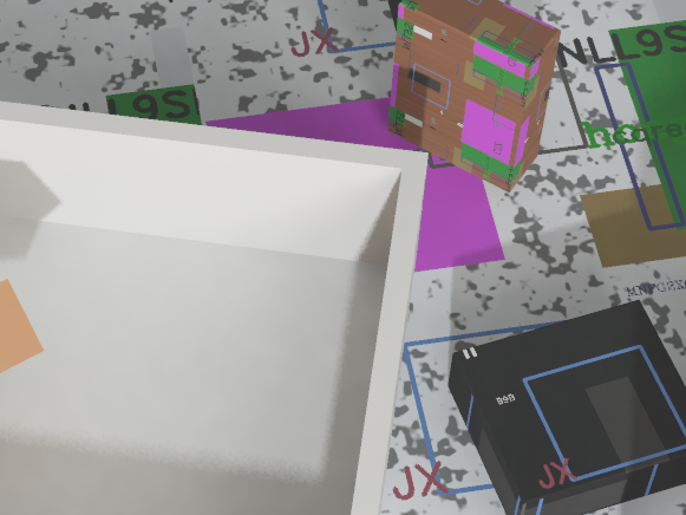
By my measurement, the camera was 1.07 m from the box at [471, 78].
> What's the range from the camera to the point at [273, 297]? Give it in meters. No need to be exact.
1.07 m
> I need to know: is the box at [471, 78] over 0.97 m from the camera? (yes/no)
yes
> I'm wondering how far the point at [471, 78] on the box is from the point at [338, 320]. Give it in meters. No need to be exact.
0.14 m
